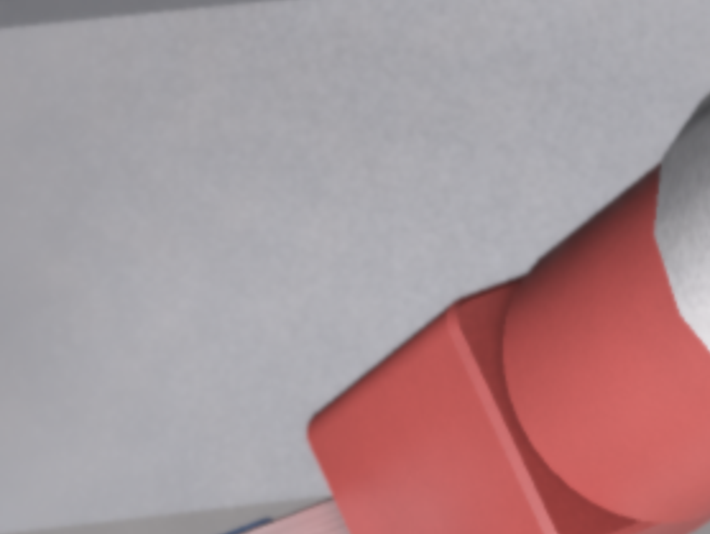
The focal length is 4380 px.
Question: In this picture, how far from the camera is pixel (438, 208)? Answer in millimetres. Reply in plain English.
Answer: The z-distance from the camera to pixel (438, 208) is 1193 mm.

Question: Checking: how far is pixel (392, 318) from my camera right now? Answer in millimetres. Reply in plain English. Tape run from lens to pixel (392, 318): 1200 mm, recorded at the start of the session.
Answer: The z-distance from the camera to pixel (392, 318) is 1200 mm.

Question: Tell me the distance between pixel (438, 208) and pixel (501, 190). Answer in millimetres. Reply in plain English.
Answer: The direct distance between pixel (438, 208) and pixel (501, 190) works out to 18 mm.

